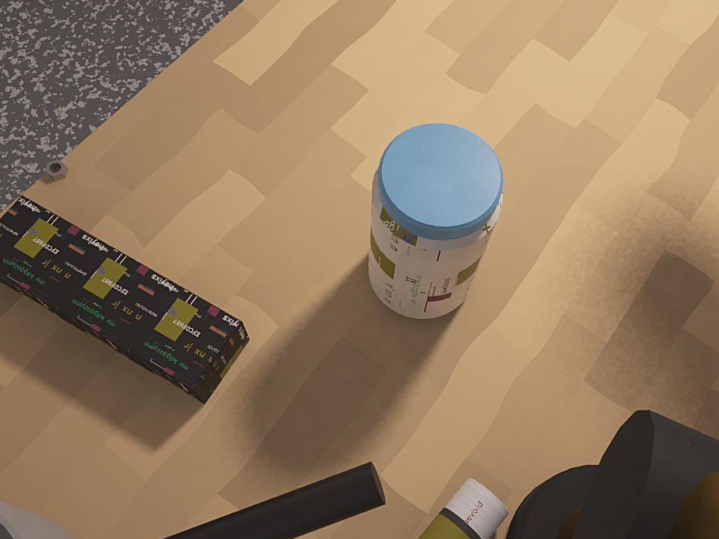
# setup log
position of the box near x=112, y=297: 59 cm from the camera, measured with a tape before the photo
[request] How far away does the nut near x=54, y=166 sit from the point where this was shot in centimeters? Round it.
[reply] 69
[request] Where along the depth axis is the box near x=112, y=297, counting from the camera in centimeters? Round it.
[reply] 59
